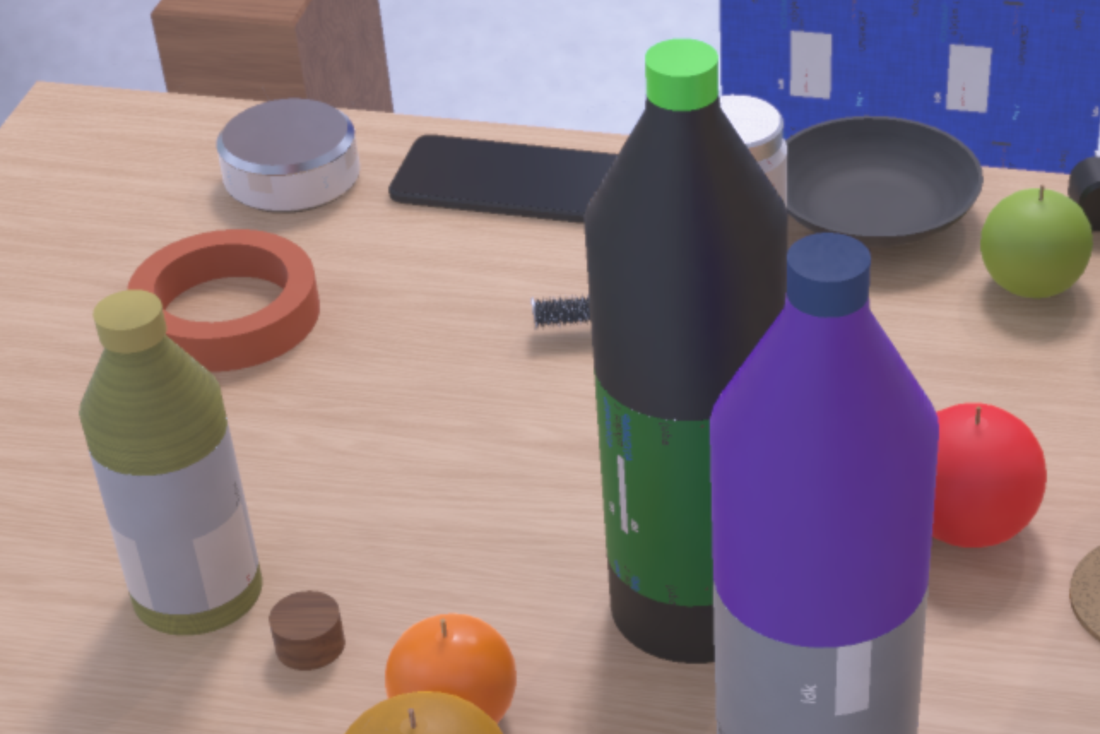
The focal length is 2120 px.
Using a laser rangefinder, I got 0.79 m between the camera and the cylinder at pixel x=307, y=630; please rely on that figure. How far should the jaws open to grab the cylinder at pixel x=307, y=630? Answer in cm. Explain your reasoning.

Depth = 79.0 cm (as stated)
Edge pixels: (272, 637), (341, 623)
Apparent size = √((341 − 272)² + (637 − 623)²) = 70 px
True size = depth × apparent size ÷ focal length = 79.0 × 70 ÷ 2120 = 2.6 cm
